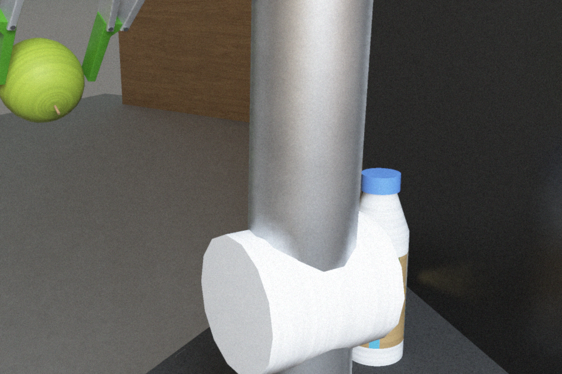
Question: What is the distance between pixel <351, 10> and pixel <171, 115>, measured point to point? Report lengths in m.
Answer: About 5.626 meters.

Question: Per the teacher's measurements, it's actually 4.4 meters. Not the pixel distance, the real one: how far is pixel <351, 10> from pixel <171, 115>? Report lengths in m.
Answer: 4.4 meters.

